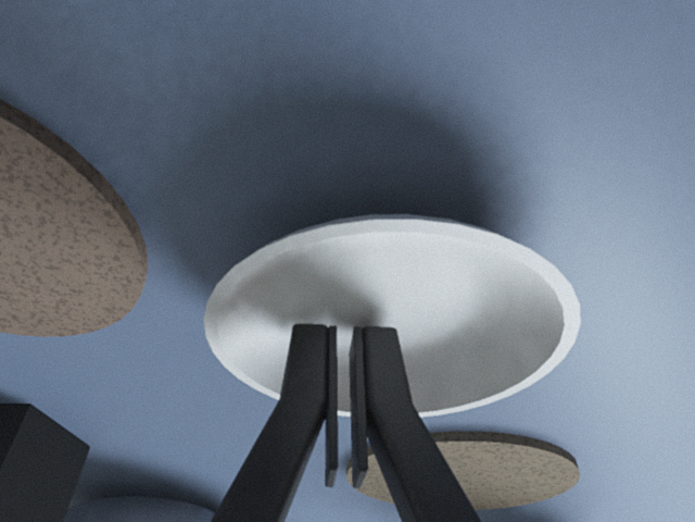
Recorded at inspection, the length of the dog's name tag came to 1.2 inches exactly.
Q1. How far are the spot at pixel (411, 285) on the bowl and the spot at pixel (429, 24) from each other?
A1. 2.3 inches.

